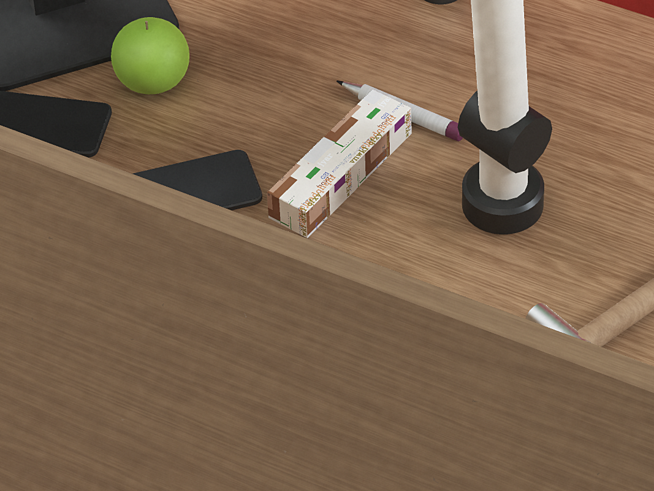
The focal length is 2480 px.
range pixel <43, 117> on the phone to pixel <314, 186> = 31 centimeters
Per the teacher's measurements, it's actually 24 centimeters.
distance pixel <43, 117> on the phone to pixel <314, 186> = 24 centimeters
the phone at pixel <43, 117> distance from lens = 196 centimeters
